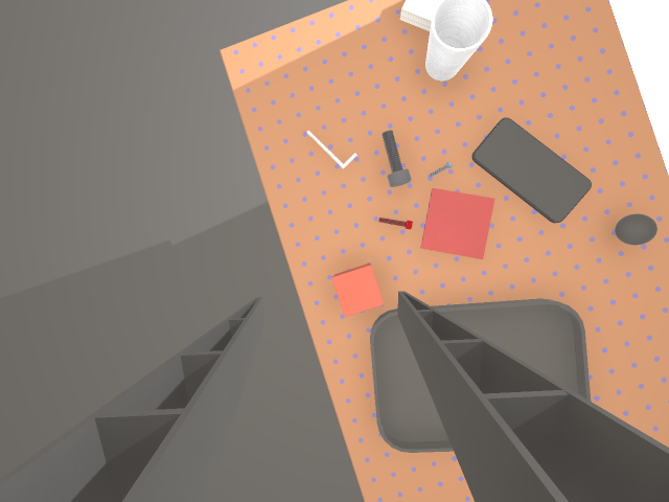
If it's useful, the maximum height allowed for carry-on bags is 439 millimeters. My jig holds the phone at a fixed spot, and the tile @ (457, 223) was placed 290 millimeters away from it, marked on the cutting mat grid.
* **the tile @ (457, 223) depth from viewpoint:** 290 millimeters
